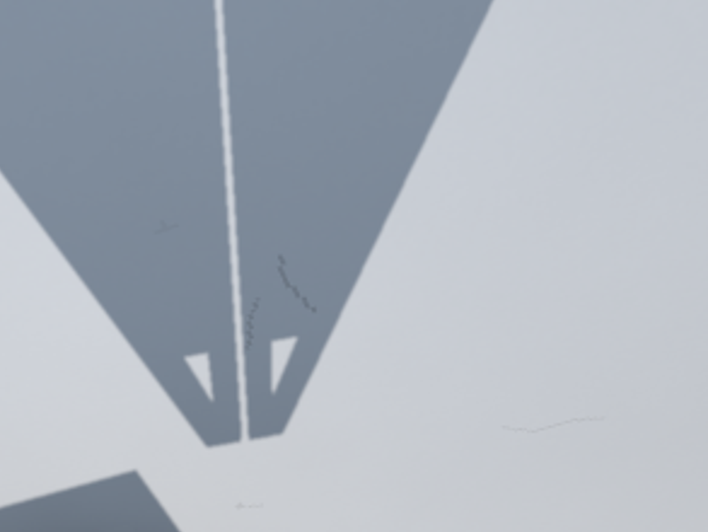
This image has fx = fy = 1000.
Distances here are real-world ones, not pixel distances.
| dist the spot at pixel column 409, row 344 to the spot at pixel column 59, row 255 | 1.7 inches |
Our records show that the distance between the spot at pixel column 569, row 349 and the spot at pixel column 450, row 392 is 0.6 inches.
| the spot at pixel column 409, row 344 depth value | 4.7 inches |
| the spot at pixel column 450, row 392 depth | 5.1 inches |
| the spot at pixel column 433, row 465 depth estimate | 5.5 inches |
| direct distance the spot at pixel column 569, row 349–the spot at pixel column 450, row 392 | 0.6 inches |
